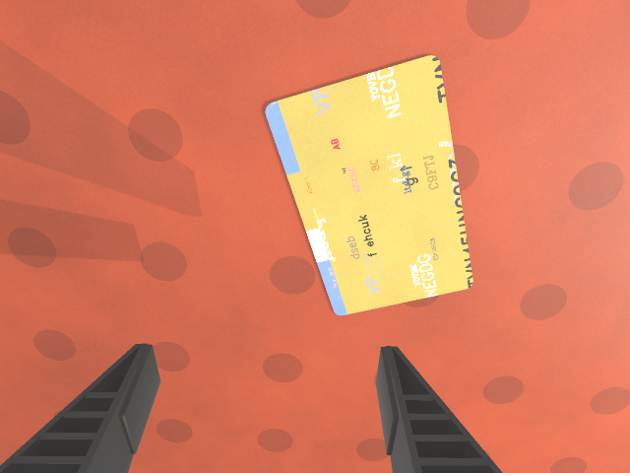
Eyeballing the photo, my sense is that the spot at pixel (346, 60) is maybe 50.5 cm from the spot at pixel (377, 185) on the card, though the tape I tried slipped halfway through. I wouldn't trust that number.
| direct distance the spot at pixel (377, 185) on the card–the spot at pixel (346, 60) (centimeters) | 4.1 |
